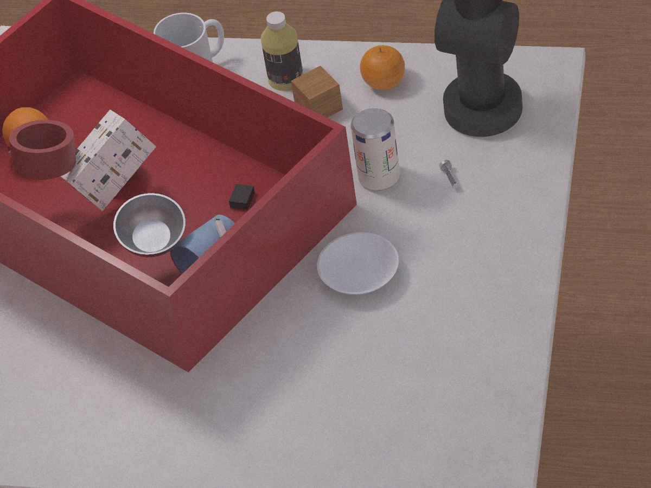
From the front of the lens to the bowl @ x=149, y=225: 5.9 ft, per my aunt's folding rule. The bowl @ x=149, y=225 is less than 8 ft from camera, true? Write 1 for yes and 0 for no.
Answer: 1
